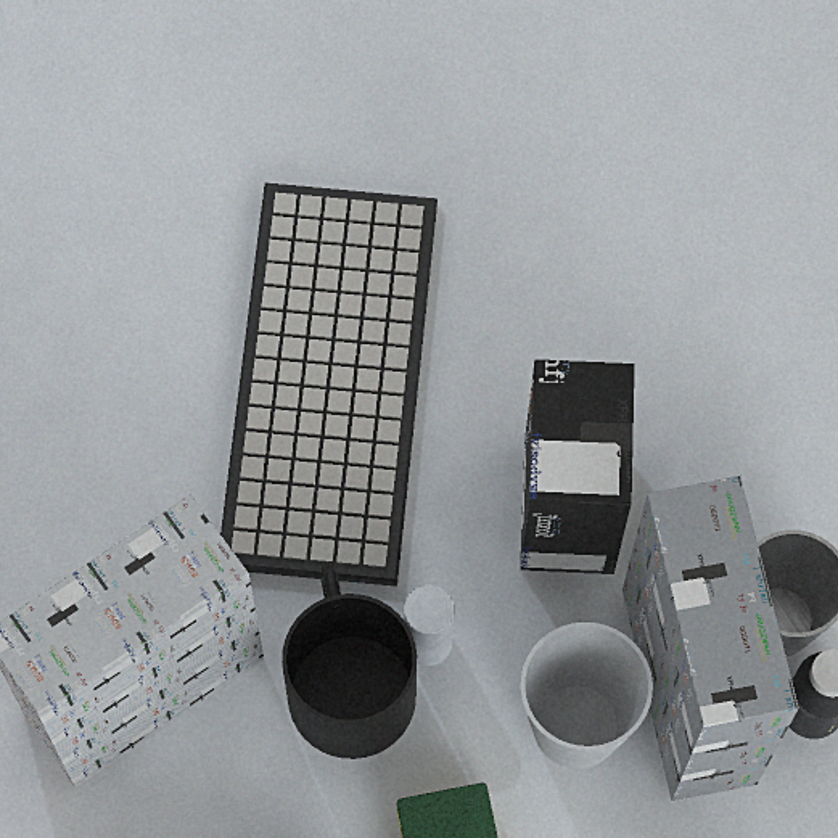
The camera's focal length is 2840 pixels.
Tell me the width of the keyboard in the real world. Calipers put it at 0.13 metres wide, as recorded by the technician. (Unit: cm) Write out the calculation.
True span = 13.0 cm (as stated)
There's nothing to calculate: the width is 13.0 cm.
